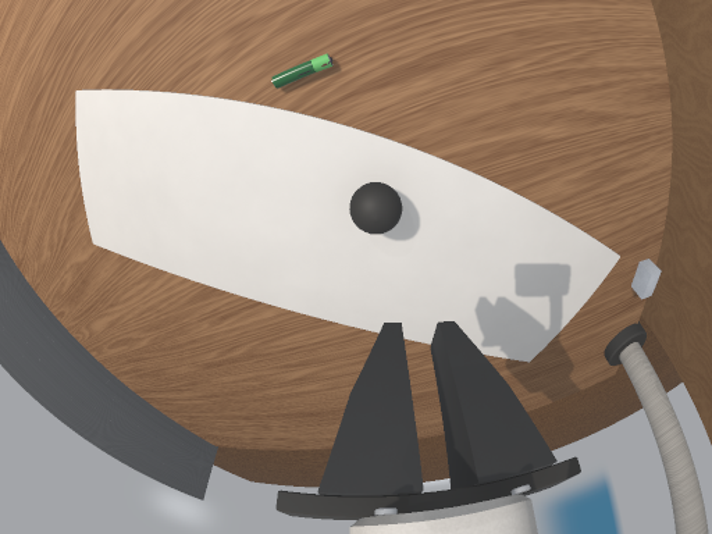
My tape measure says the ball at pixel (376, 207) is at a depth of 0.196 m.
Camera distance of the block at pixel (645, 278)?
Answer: About 0.238 m.
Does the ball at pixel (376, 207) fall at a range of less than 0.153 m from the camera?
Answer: Nope.
